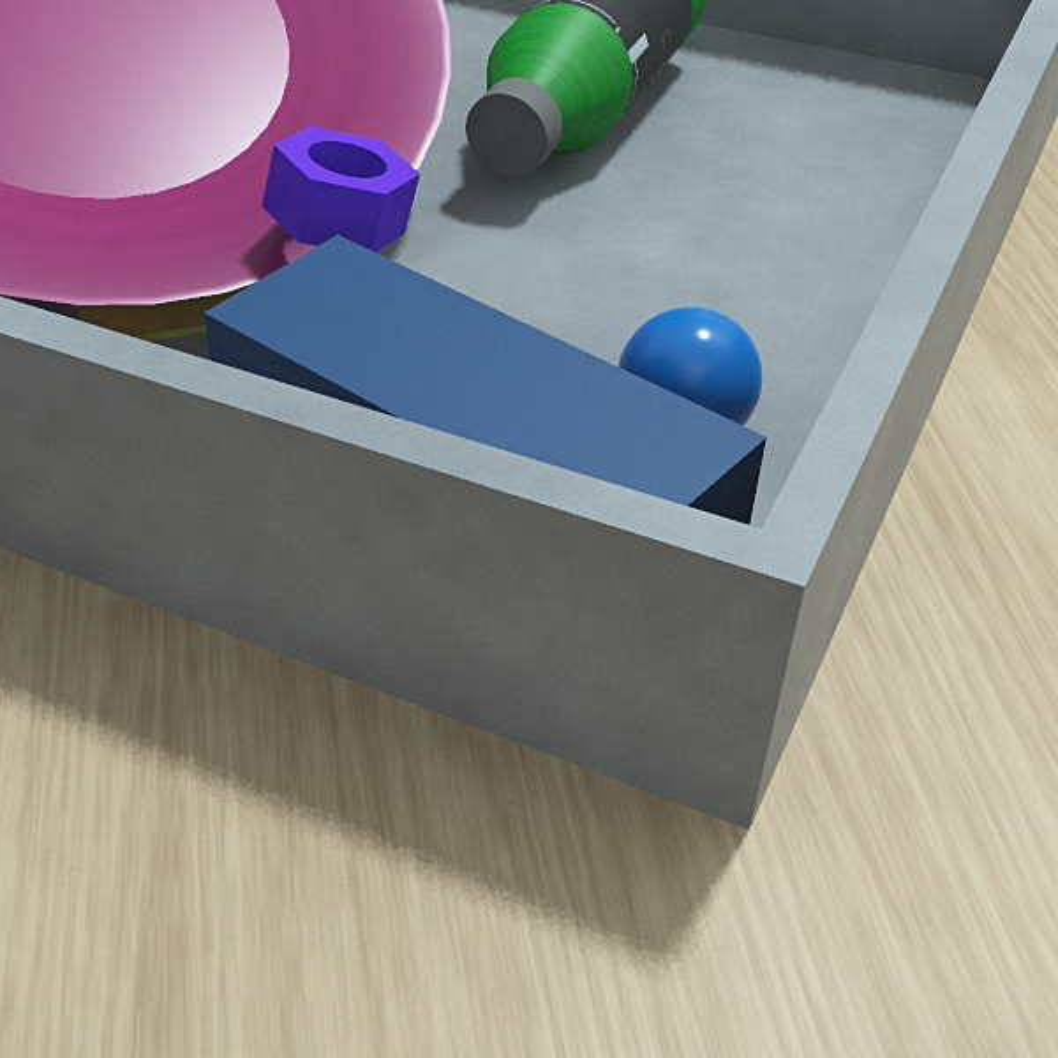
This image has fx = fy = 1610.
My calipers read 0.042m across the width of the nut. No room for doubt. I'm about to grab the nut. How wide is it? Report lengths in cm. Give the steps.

Real size = 4.2 cm (given)
So the width is 4.2 cm.
